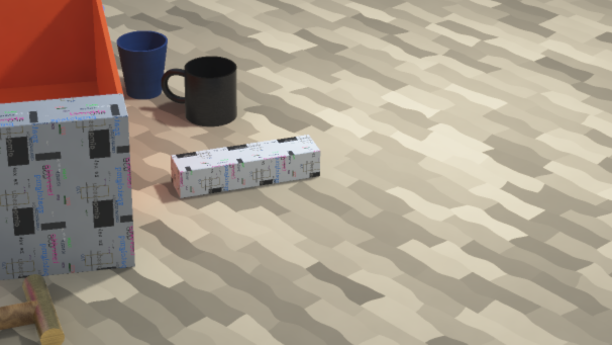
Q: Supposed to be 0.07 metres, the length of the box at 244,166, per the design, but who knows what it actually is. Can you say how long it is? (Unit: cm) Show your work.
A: Distance ≈ 184.8 cm
Endpoints: (171, 177), (319, 154)
Apparent size = √((319 - 171)² + (177 - 154)²) = 150 px
Focal length ≈ 1430 px
Actual size = distance × apparent size / focal length = 184.8 × 150 / 1430 = 19.4 cm
